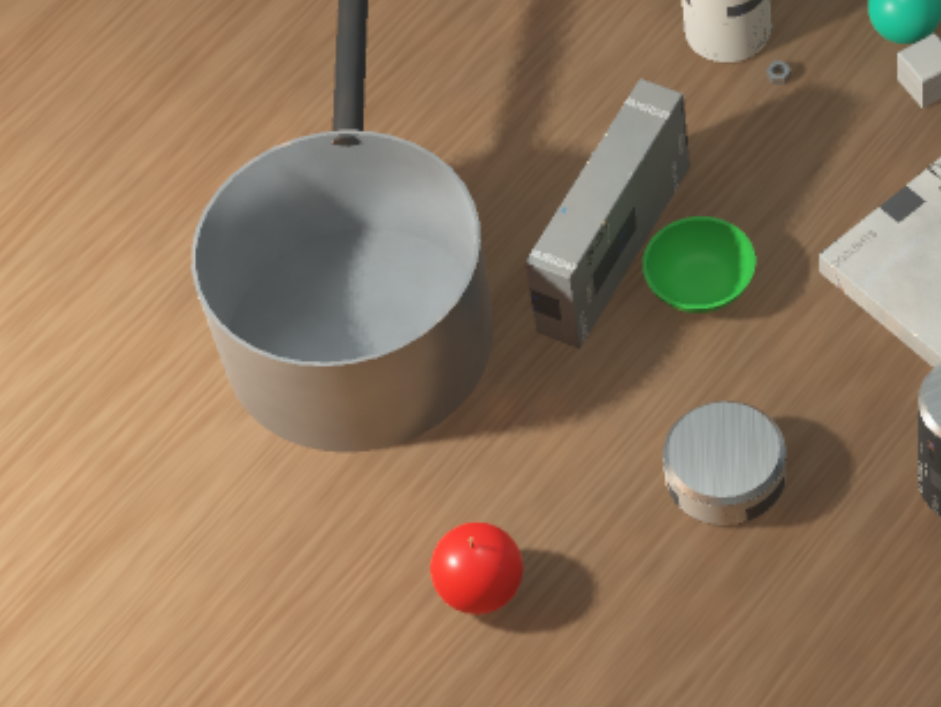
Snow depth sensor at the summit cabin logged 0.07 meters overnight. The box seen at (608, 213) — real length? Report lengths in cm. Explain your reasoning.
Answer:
Depth ~ 239.0 cm
Opposite edges: (536, 332), (679, 96)
Size in pixels = sqrt((679 - 536)**2 + (332 - 96)**2) = 276 px
Focal length ~ 3330 px
Actual size = depth * size in pixels / focal length = 239.0 * 276 / 3330 = 19.8 cm
